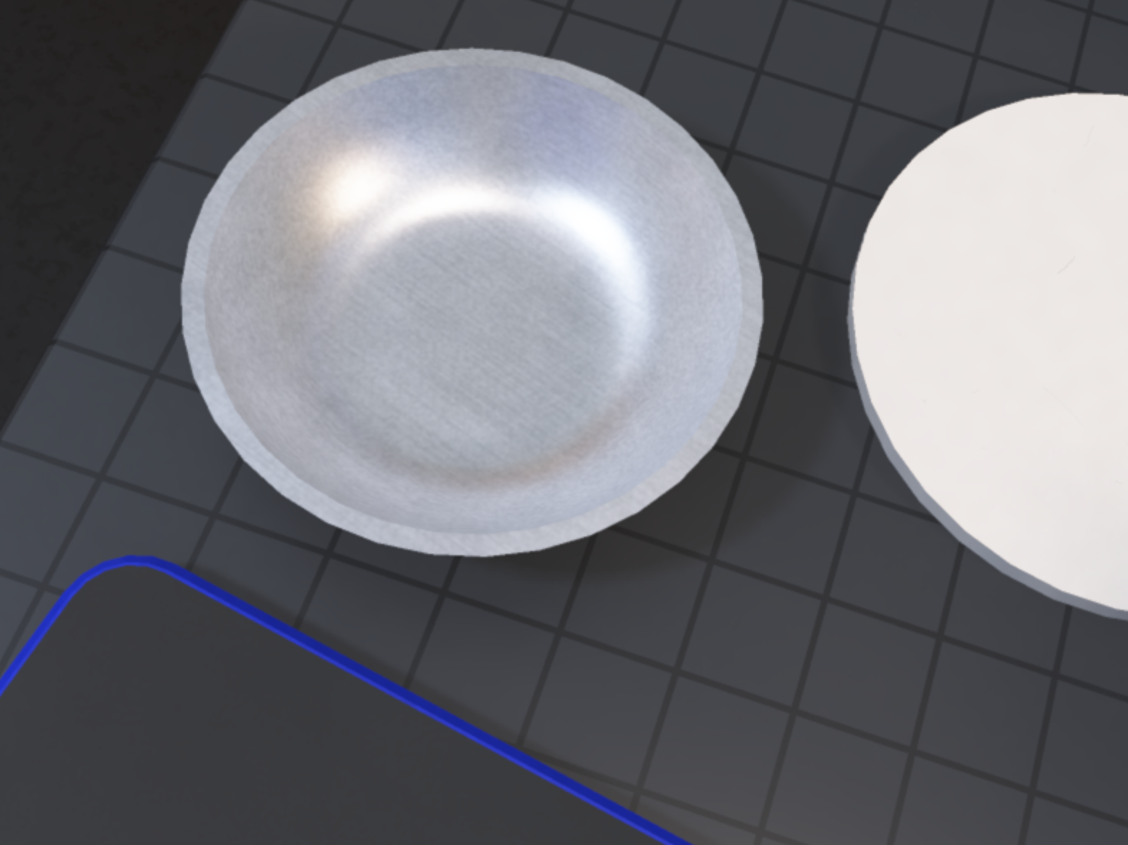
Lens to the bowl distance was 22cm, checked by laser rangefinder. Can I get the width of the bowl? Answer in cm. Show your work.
Distance = 22.0 cm, as given
Endpoints: (183, 311), (761, 293)
Apparent size = √((761 - 183)² + (311 - 293)²) = 578 px
Focal length ≈ 1570 px
Physical size = distance × apparent size / focal length = 22.0 × 578 / 1570 = 8.1 cm
